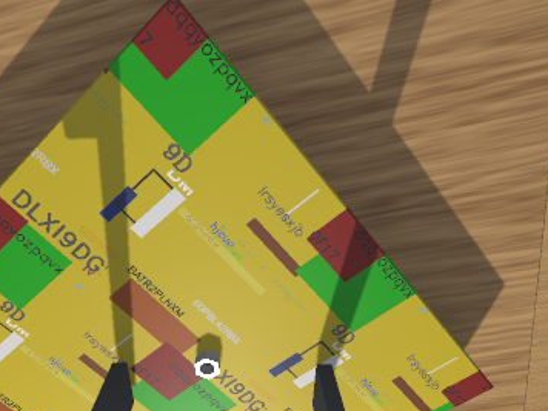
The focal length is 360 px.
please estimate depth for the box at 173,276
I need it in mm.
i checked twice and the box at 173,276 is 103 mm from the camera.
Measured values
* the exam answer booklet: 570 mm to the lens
Depth: 103 mm.

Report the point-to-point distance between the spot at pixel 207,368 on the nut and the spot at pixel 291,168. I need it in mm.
71 mm

